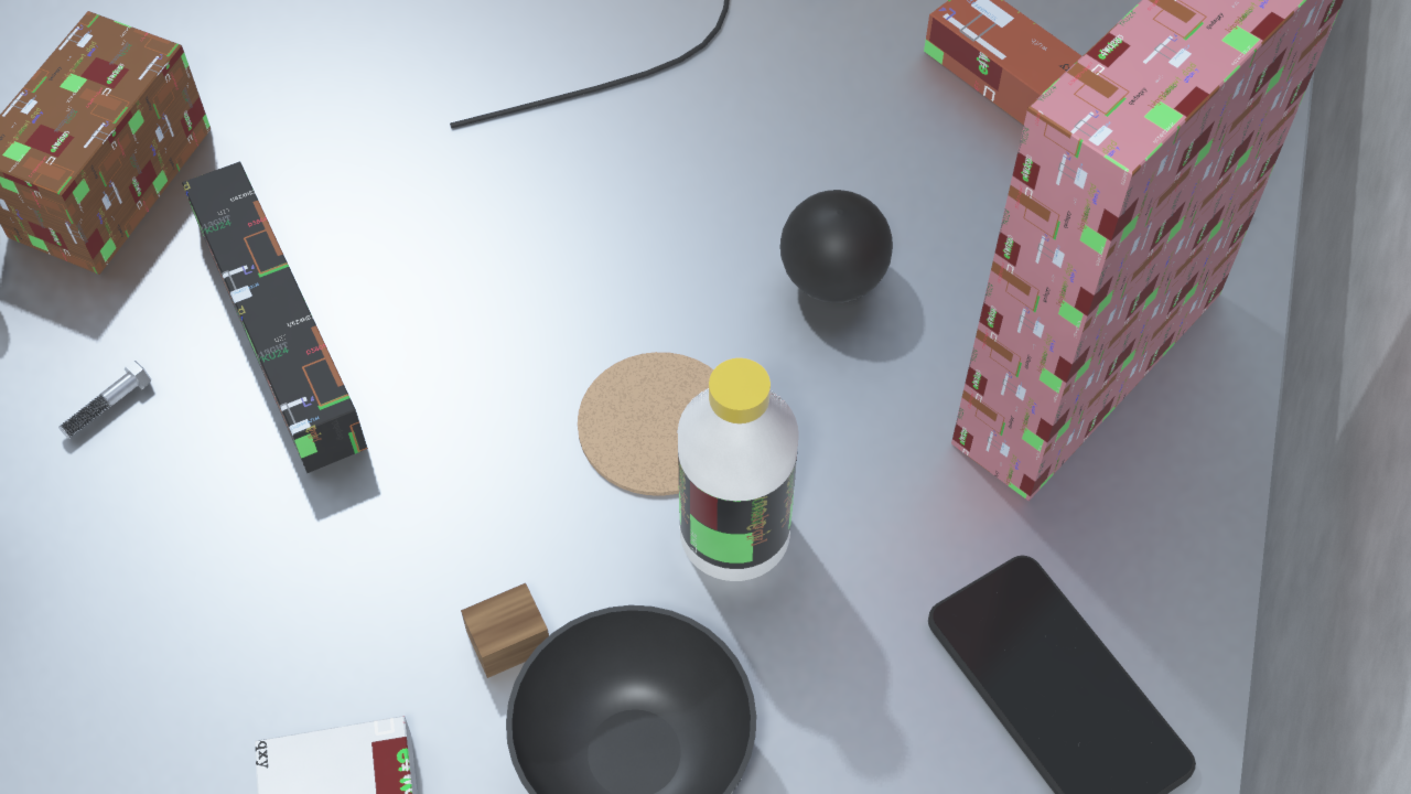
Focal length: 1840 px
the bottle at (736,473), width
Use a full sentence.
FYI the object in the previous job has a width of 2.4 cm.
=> Edge to edge, the bottle at (736,473) spans 5.9 cm.
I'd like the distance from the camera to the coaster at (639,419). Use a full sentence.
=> Along the camera's viewing axis, the coaster at (639,419) is 106.3 cm out.
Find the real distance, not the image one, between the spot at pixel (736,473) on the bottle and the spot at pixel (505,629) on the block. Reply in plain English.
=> Straight-line distance, the spot at pixel (736,473) on the bottle to the spot at pixel (505,629) on the block: 15.6 cm.
